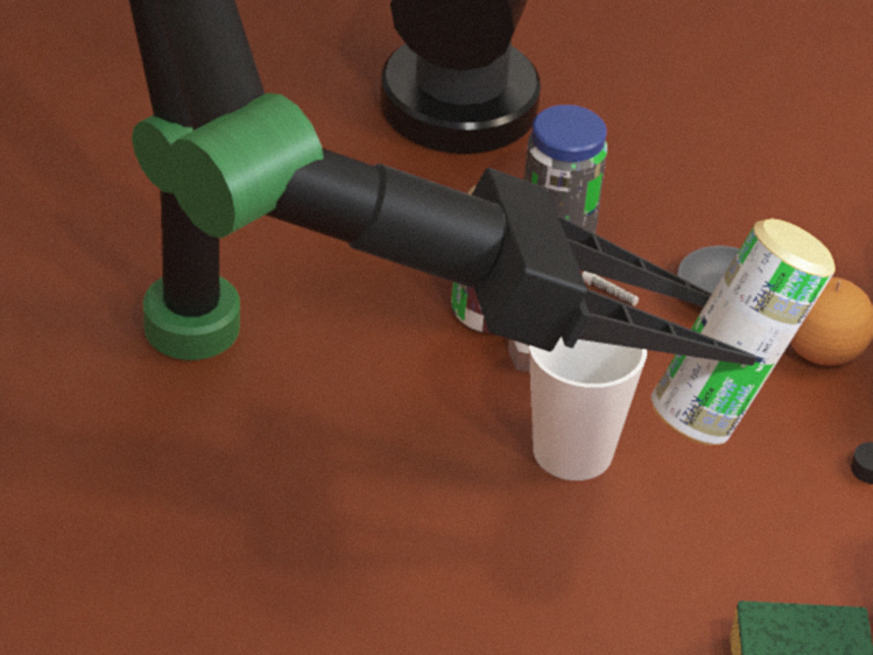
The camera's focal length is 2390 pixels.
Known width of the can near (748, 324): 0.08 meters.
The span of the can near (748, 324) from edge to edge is 0.08 meters.
